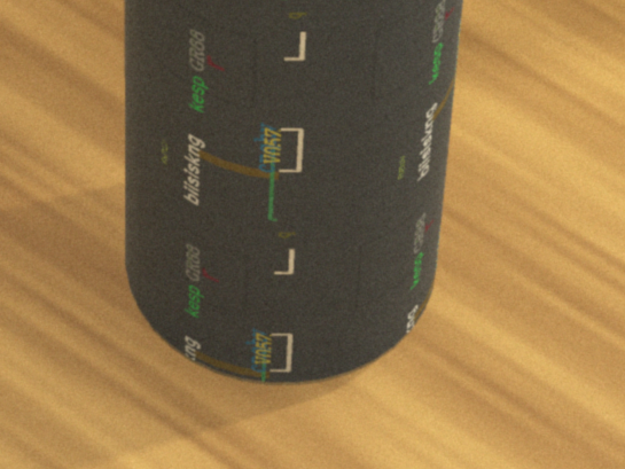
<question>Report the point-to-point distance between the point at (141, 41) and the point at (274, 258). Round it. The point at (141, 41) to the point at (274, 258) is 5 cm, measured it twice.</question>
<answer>5 cm.</answer>
